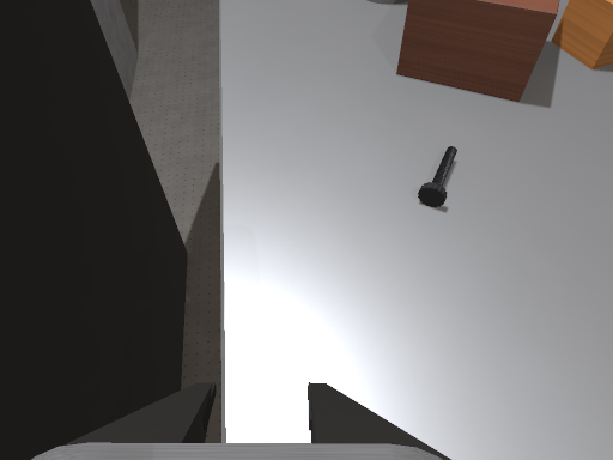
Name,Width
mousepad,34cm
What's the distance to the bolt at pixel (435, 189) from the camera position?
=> 22.7cm
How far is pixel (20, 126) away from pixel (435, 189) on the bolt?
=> 45.8cm
